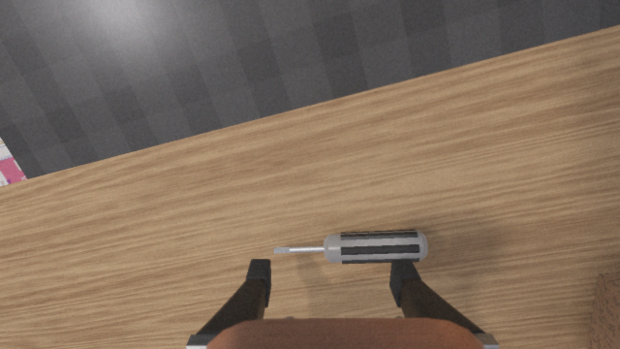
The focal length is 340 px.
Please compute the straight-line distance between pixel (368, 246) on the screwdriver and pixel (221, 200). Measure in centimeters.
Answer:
9.2 centimetres.
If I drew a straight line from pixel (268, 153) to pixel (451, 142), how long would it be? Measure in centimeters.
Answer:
9.9 centimetres.
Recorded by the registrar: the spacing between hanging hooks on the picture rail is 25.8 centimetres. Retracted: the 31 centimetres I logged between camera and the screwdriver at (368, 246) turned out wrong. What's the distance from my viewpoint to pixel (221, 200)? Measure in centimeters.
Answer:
20.7 centimetres.
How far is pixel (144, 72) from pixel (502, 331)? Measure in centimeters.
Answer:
27 centimetres.
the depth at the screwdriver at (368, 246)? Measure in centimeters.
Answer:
19 centimetres.
